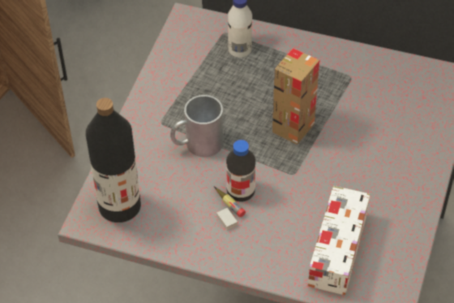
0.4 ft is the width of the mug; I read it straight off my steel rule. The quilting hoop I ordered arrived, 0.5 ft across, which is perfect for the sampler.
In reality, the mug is 0.4 ft wide.
